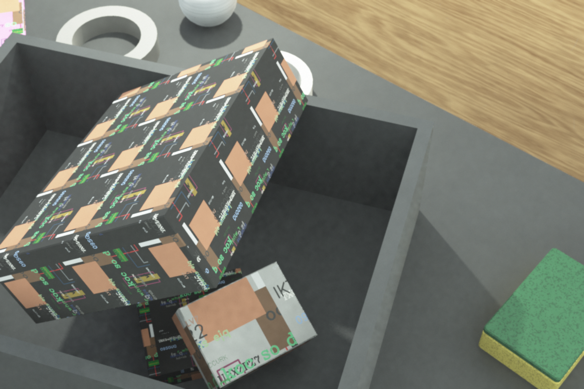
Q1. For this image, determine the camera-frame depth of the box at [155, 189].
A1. 21 in

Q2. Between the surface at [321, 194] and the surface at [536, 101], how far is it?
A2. 22 in

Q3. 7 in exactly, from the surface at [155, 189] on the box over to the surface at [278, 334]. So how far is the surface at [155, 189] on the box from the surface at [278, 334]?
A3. 7 in

